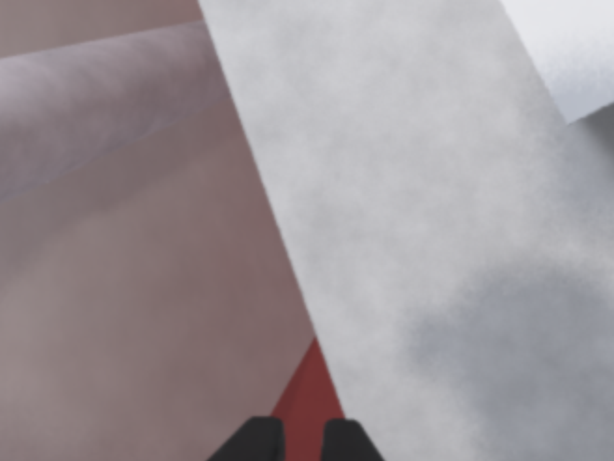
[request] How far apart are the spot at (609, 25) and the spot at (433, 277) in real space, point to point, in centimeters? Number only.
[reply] 18
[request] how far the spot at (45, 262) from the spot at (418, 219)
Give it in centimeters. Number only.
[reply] 46
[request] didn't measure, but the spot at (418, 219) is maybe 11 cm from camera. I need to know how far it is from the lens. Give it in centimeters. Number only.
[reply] 42
